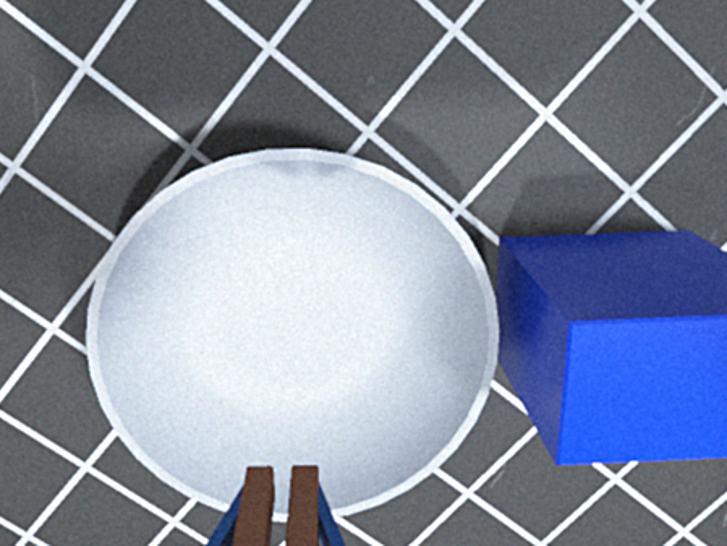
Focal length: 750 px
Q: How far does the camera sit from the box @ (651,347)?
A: 190mm
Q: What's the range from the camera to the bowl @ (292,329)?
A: 250mm
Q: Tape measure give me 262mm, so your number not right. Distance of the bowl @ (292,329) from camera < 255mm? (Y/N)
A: N
